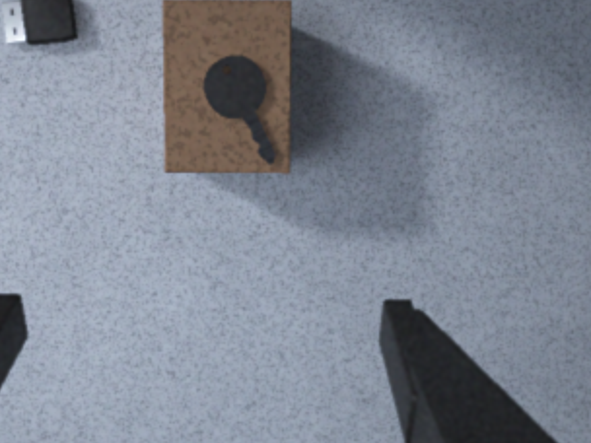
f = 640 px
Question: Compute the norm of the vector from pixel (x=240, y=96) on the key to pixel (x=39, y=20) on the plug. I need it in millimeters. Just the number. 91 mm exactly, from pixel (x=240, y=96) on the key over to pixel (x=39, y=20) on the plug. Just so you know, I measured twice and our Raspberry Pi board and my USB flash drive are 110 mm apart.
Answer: 91

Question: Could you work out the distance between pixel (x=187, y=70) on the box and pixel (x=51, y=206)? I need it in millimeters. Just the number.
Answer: 90

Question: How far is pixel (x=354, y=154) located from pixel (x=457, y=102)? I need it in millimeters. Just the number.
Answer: 46

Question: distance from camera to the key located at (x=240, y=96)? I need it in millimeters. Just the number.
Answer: 207

